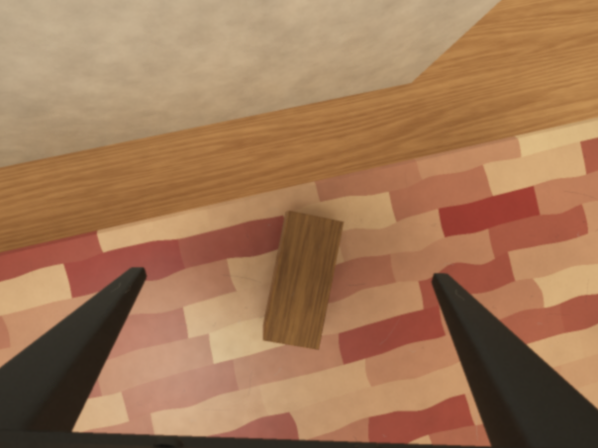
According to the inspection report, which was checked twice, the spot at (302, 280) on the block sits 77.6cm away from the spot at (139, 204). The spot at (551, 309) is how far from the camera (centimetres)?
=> It's 24.1cm away.
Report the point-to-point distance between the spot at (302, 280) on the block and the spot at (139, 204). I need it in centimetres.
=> Based on your figure, 77.6cm.
